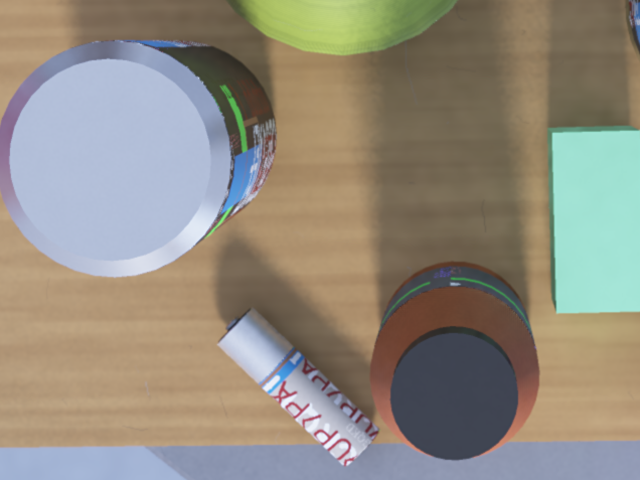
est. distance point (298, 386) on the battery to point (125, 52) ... 6in
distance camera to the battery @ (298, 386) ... 25in
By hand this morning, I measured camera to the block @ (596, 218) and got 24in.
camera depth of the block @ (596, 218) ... 24in
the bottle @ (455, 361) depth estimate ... 21in
